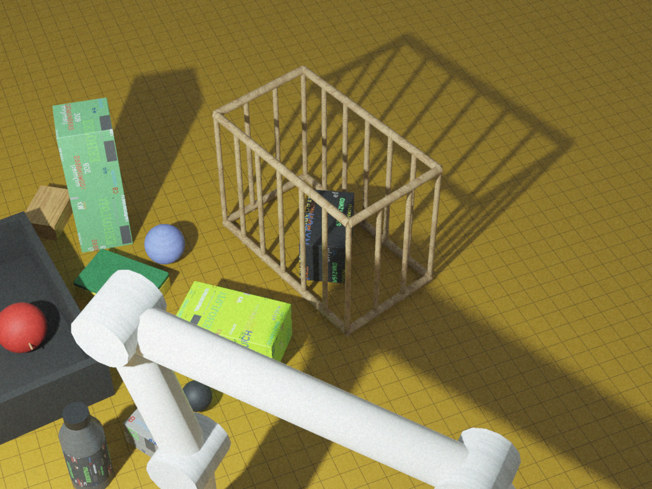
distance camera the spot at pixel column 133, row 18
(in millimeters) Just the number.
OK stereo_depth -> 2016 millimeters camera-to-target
2016
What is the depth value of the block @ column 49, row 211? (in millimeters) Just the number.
1633
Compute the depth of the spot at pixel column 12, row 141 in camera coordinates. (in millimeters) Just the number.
1785
